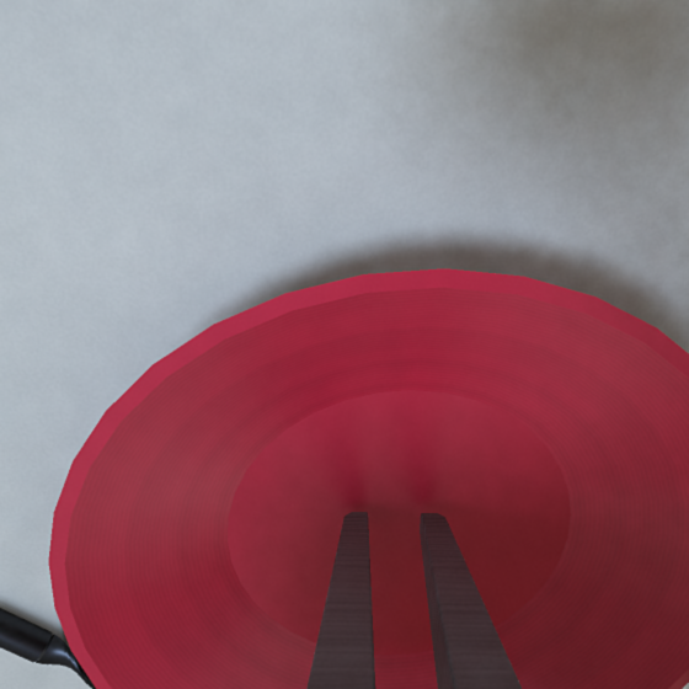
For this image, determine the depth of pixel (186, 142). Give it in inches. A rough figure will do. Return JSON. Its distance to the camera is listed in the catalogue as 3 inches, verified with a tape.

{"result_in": 3}

